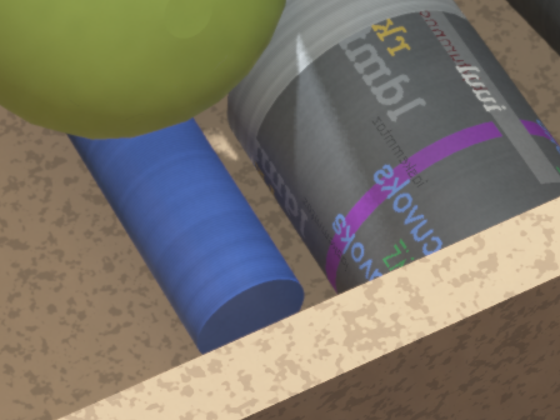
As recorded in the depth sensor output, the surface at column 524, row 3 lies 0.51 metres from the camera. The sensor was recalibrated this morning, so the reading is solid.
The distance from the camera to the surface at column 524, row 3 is 0.51 metres.
